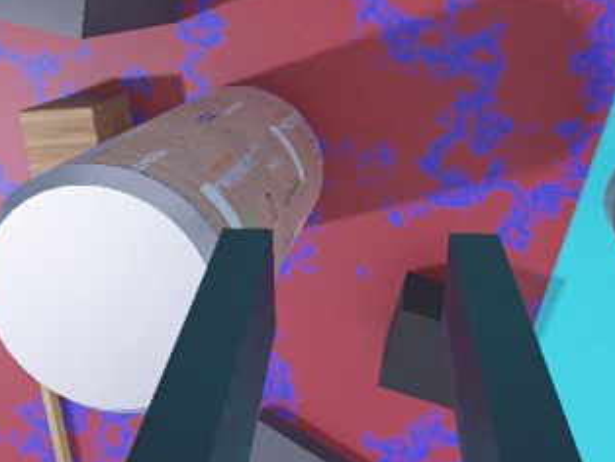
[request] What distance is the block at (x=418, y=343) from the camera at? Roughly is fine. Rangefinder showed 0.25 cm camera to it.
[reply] It looks closer to 0.25 m, so I'd double-check that 0.25 cm.
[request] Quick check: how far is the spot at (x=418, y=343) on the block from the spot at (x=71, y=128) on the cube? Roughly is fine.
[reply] about 0.15 m
